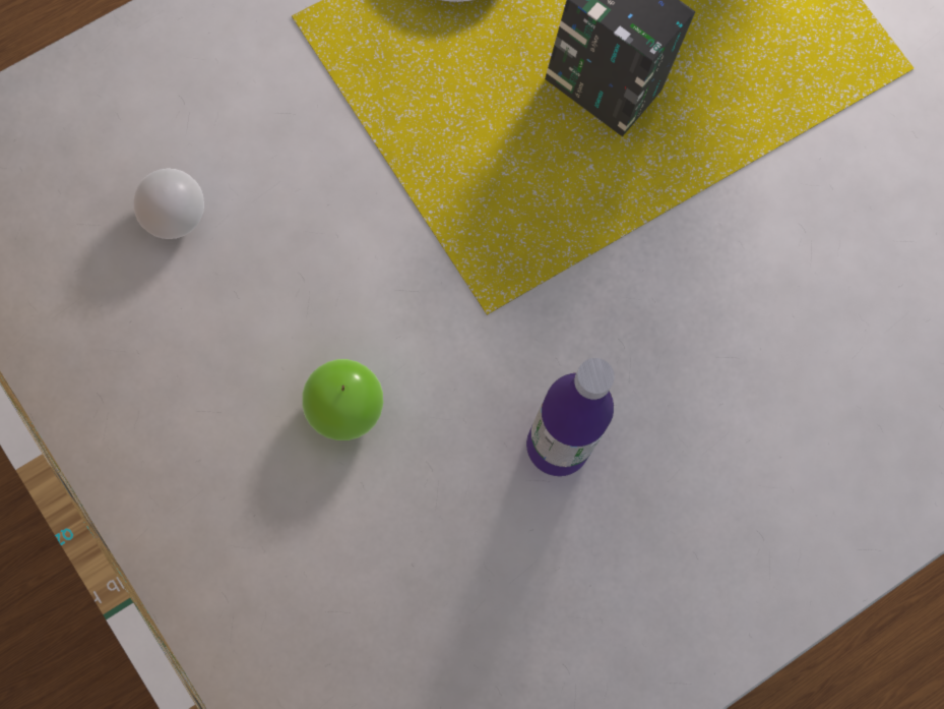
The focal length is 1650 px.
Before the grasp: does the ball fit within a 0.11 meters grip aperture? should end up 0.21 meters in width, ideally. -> Yes.
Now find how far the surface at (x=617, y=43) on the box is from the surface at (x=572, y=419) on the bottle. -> 0.36 meters.
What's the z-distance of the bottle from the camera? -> 1.39 meters.
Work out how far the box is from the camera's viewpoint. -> 1.51 meters.
